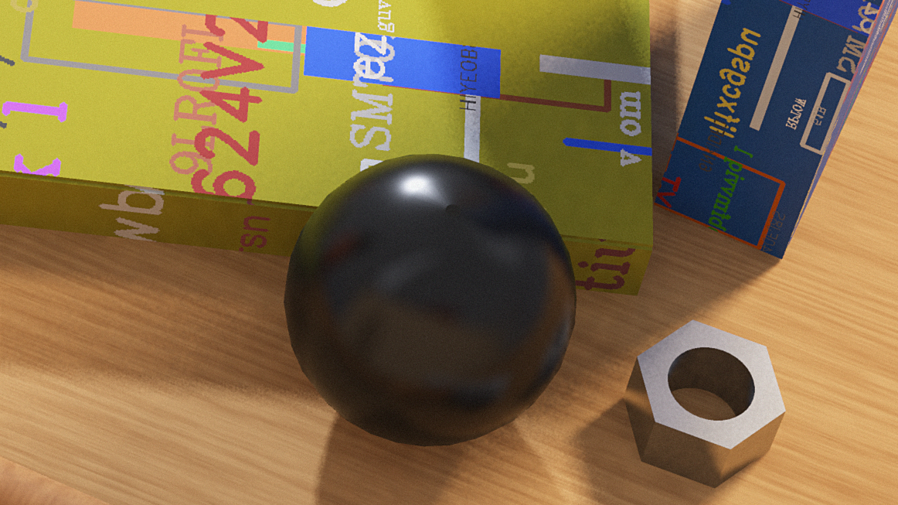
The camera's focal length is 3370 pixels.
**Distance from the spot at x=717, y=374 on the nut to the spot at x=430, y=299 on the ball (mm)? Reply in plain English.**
Going straight from the spot at x=430, y=299 on the ball to the spot at x=717, y=374 on the nut covers 96 mm.

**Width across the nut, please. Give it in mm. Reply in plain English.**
The width across the nut works out to 37 mm.

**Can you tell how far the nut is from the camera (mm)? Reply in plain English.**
The distance between the lens and the nut is 804 mm.

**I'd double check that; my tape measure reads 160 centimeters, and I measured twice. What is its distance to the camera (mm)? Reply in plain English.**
The nut sits 1600 mm from the camera.

